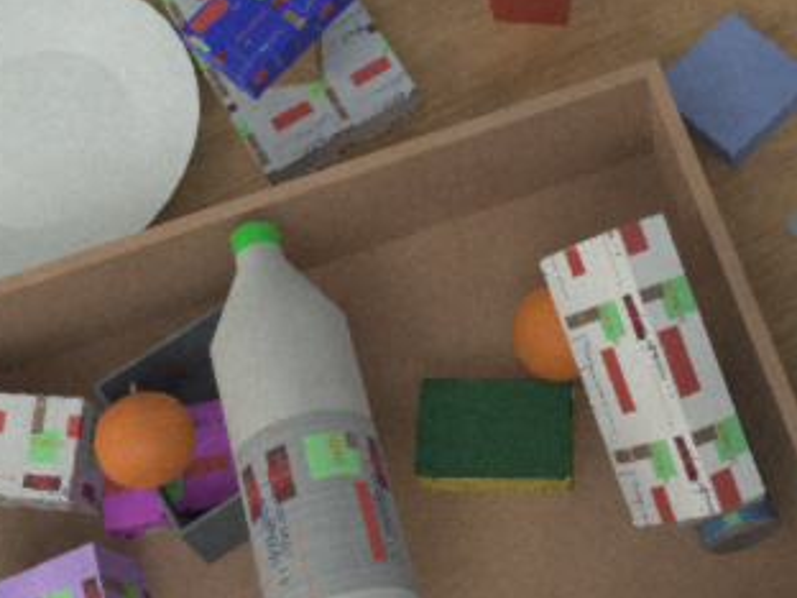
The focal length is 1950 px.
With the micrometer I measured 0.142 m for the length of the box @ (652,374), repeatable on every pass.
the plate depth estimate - 1.184 m
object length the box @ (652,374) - 0.142 m
